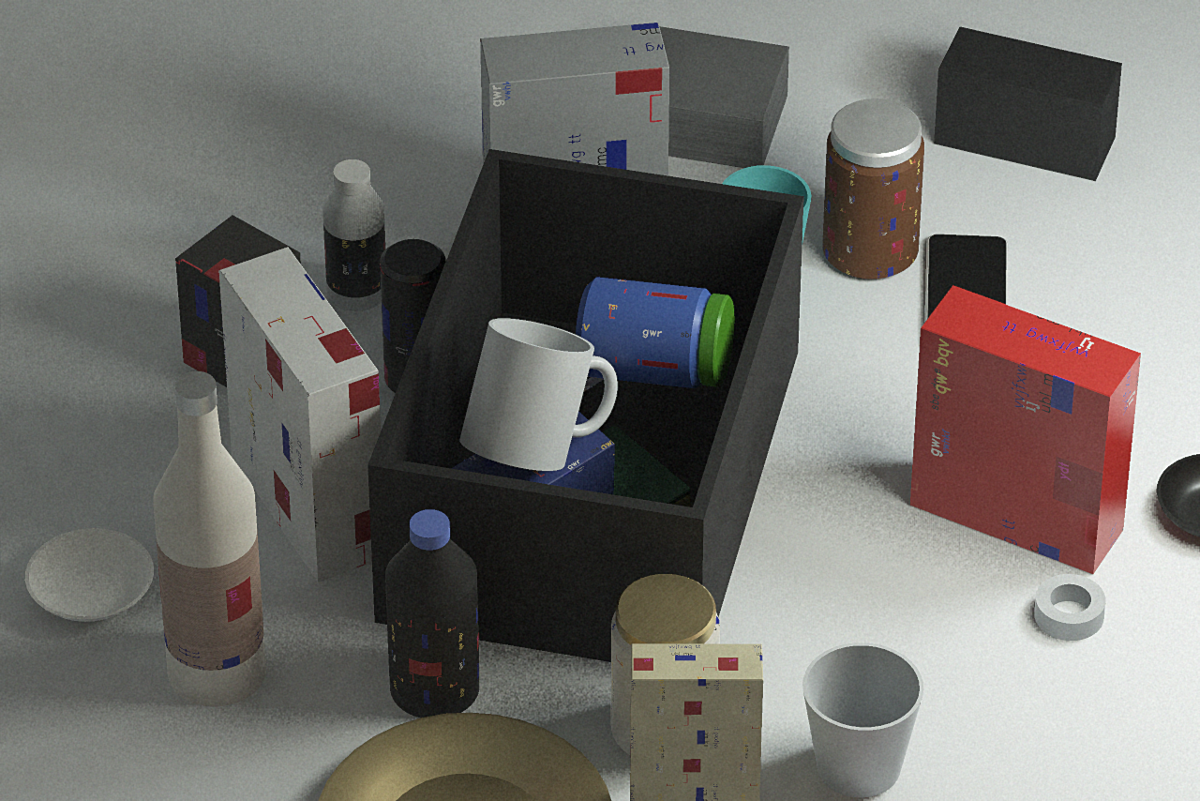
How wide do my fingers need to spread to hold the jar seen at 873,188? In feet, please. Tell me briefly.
0.3 ft
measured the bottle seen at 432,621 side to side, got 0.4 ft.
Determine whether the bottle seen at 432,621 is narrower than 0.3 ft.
no
